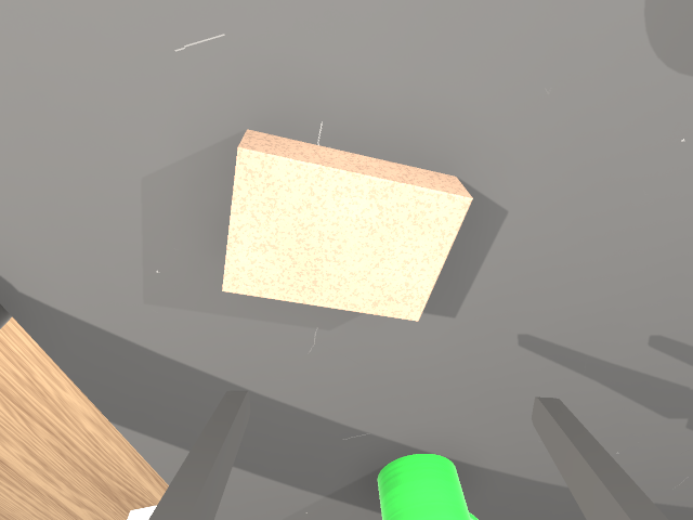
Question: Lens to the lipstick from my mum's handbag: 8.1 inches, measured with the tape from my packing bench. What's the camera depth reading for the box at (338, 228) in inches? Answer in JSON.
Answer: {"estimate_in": 7.6}

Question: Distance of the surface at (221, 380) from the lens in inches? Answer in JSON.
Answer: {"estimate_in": 11.2}

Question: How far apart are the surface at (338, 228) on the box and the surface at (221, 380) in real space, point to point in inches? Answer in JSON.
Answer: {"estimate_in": 6.3}

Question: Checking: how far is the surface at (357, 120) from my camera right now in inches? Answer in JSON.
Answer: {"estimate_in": 7.7}

